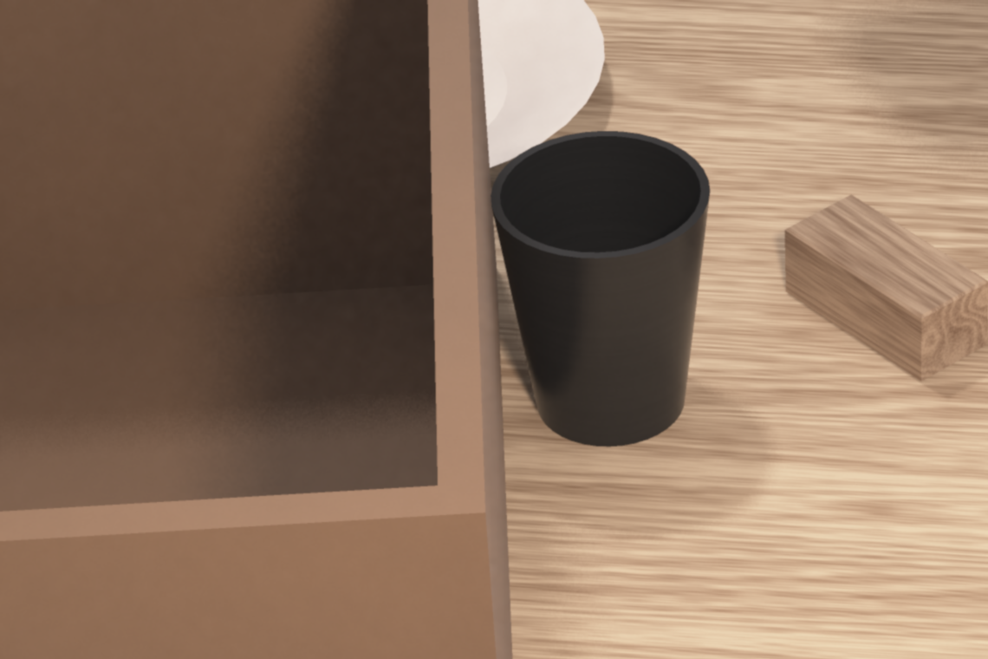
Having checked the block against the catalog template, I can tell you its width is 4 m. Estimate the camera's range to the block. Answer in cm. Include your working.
4 m can't be right, so I'll go by the picture.
Physical size ≈ 4.0 cm
Endpoints: (853, 337), (918, 237)
Size in pixels = √((918 - 853)² + (337 - 237)²) = 119 px
Focal length ≈ 4280 px
Distance = focal length × physical size / size in pixels = 4280 × 4.0 / 119 = 143.9 cm
